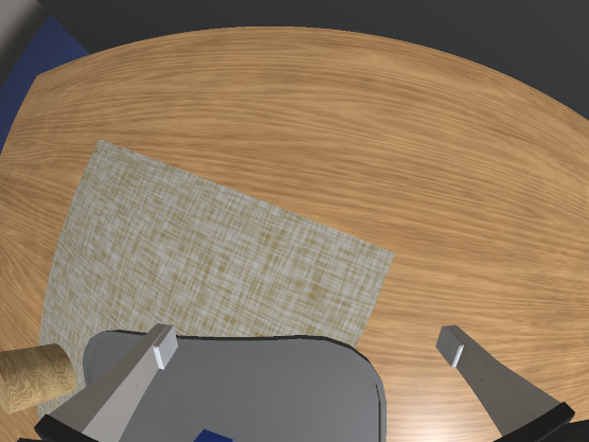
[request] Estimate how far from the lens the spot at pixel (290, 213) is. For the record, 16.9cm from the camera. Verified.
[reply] 16.9cm
